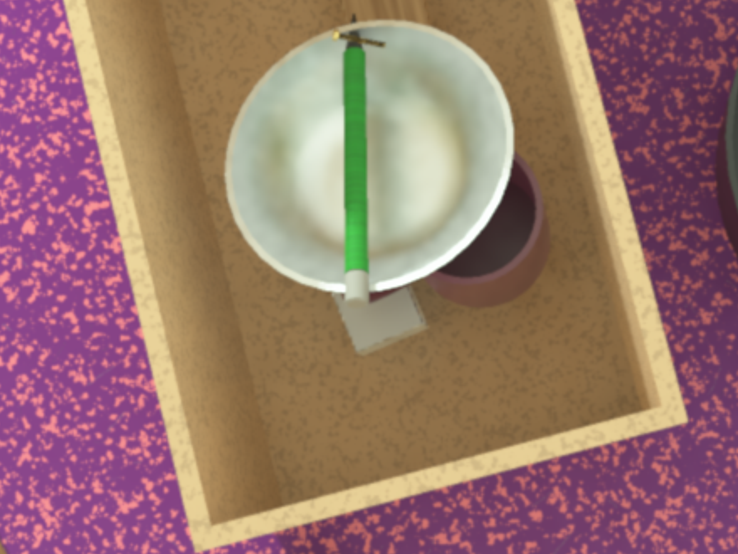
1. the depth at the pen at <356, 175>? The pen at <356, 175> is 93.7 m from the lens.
93.7 m can't be right. It looks like about 93.7 cm.
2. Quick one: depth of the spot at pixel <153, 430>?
108.4 cm
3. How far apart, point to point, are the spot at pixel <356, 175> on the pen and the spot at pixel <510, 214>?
13.4 cm
